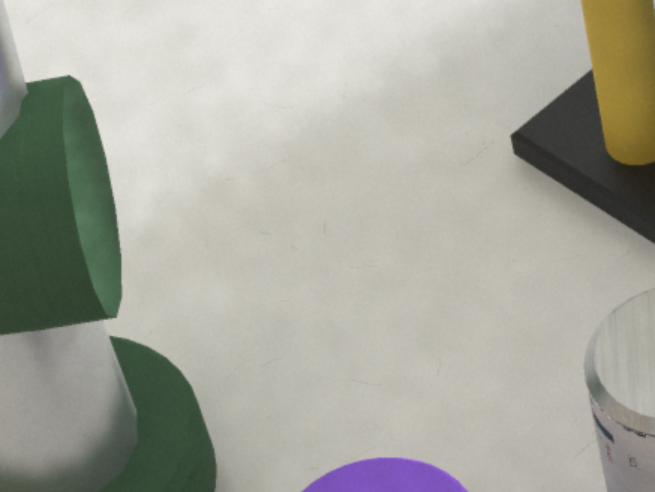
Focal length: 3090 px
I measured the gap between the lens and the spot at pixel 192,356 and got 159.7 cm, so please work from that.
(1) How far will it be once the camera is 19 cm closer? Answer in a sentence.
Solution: Going by the figure you gave, it's 140.7 cm.
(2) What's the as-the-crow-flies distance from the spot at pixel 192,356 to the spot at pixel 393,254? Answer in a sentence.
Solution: It comes to 11.9 cm.
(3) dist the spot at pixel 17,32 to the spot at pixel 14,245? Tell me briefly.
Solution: 46.7 cm
